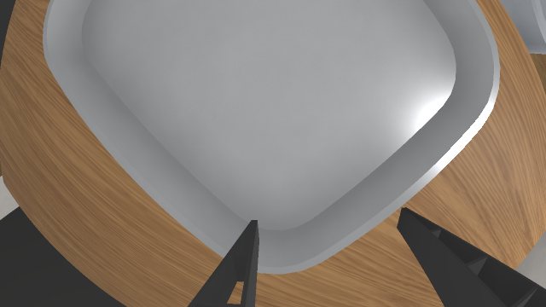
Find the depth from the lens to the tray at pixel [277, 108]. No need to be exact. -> The depth is 0.13 m.
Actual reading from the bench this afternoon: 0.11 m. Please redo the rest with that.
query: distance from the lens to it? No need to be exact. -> The answer is 0.11 m.
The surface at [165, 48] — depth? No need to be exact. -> That's 0.1 m.
